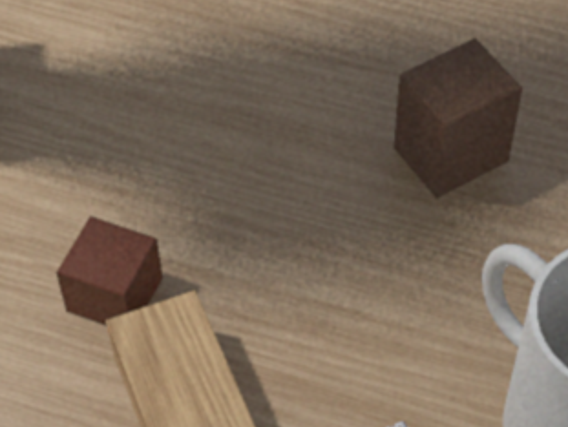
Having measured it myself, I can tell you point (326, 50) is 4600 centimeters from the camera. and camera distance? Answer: I think there's been a mix-up: it looks like 86.8 centimeters, not 4600 centimeters.
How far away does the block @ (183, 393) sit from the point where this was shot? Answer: around 69 centimeters
